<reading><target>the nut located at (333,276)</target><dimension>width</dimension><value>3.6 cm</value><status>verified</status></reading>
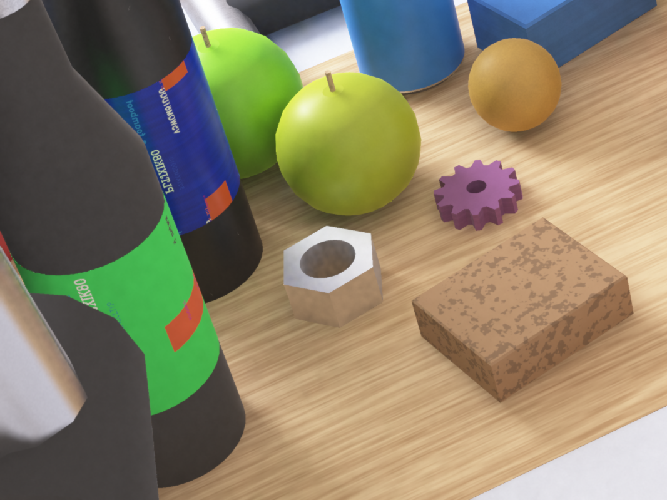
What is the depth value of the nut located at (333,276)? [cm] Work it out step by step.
Physical size ≈ 3.6 cm (your figure)
Edge pixels: (286, 290), (378, 263)
Size in pixels = √((378 - 286)² + (290 - 263)²) = 96 px
Focal length ≈ 1860 px
Depth = focal length × physical size / size in pixels = 1860 × 3.6 / 96 = 69.8 cm
